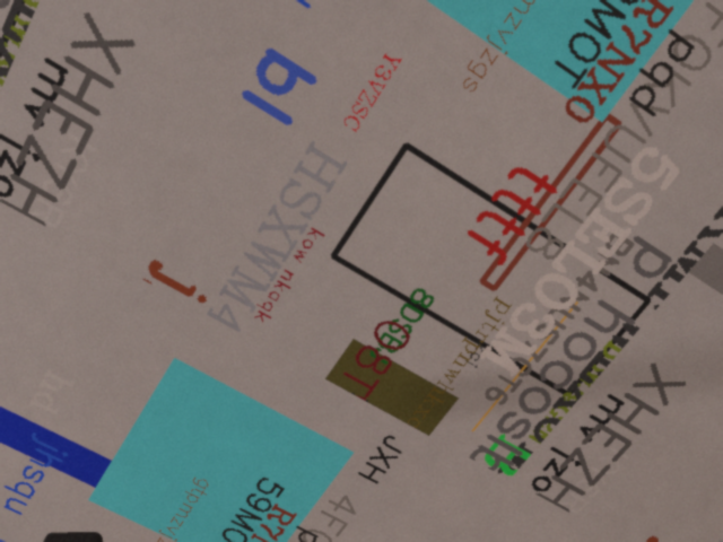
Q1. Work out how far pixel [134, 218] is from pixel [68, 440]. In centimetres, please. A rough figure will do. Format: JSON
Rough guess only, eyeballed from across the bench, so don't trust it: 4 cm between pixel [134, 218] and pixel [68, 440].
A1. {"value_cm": 5}

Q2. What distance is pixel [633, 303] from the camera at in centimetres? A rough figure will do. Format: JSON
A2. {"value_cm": 14}

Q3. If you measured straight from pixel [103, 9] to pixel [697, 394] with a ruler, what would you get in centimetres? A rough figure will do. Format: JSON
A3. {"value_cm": 13}

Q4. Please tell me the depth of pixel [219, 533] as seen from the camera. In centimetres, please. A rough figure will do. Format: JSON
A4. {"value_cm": 16}

